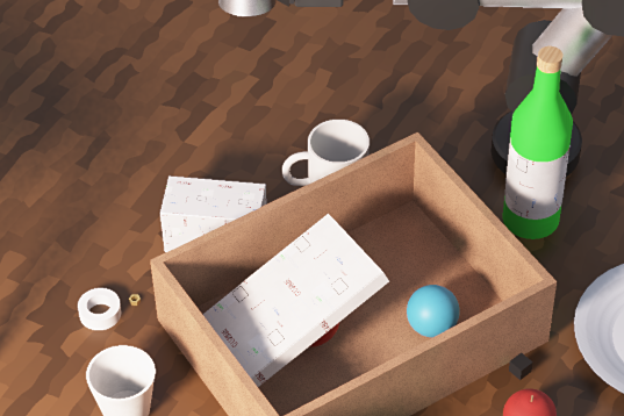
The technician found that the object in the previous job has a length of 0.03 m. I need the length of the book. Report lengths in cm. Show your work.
Distance from the camera ~ 225.1 cm
Endpoints: (230, 351), (358, 247)
Apparent size = sqrt((358 - 230)**2 + (351 - 247)**2) = 165 px
Focal length ~ 1830 px
True size = distance from the camera * apparent size / focal length = 225.1 * 165 / 1830 = 20.3 cm
